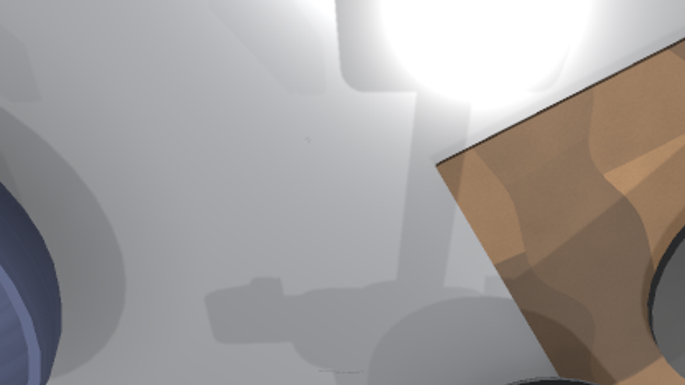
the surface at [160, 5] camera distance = 5.5 inches
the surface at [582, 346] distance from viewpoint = 6.8 inches
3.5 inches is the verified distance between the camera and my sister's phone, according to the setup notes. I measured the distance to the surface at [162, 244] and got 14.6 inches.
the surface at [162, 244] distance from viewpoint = 14.6 inches
